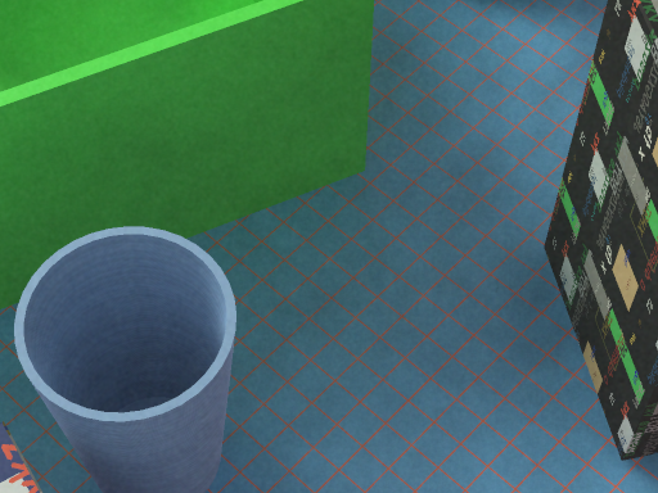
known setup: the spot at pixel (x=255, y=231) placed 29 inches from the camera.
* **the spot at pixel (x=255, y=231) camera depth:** 29 inches
